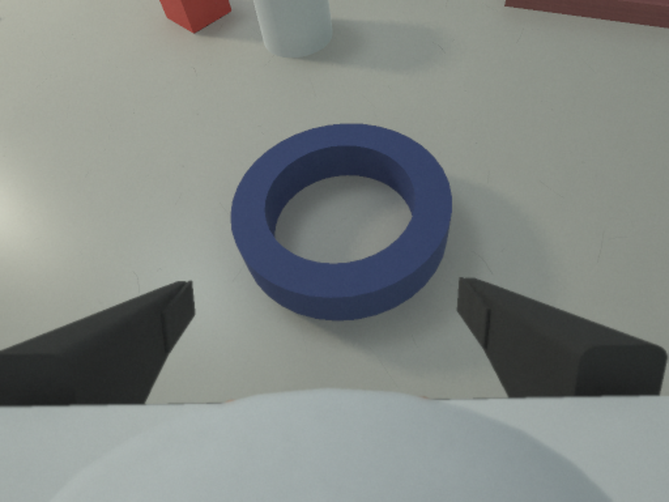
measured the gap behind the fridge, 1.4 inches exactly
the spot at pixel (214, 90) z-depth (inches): 13.1
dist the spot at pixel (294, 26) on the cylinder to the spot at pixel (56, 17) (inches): 9.8
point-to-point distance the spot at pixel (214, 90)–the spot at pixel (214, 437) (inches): 13.1
